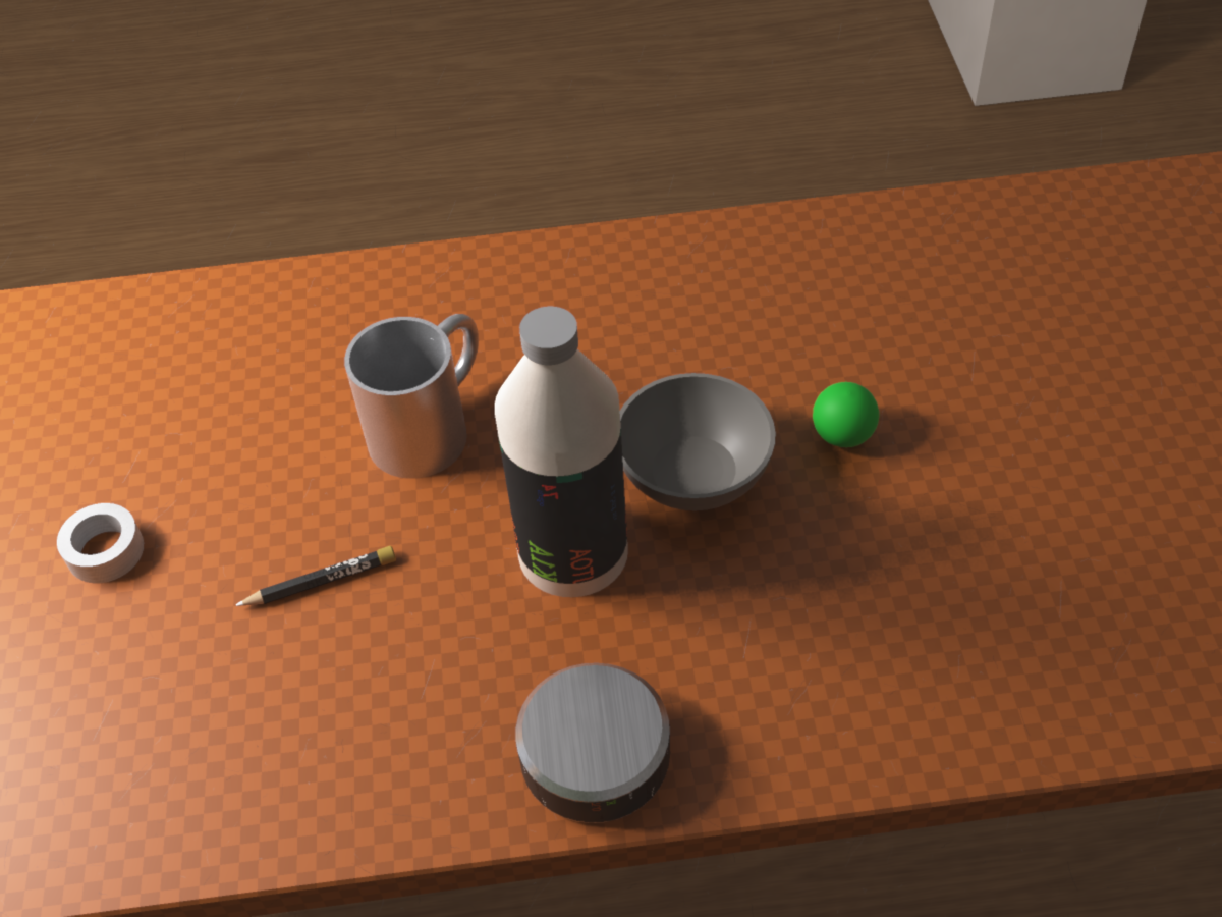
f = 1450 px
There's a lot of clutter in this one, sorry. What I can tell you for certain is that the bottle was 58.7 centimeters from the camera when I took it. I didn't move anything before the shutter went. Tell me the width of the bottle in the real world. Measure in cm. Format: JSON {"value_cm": 5}
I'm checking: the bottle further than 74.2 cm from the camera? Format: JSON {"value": false}
